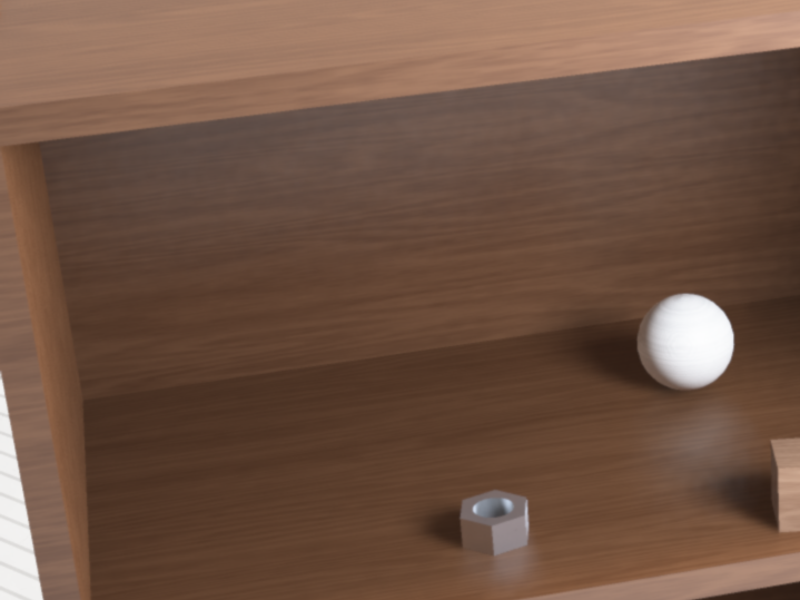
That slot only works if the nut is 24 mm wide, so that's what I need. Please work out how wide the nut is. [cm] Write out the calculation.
Depth ≈ 104.0 cm
Opposite edges: (461, 522), (527, 522)
Size in pixels = 527 - 461 = 66 px
Focal length ≈ 2110 px
True size = depth · size in pixels / focal length = 104.0 · 66 / 2110 = 3.3 cm
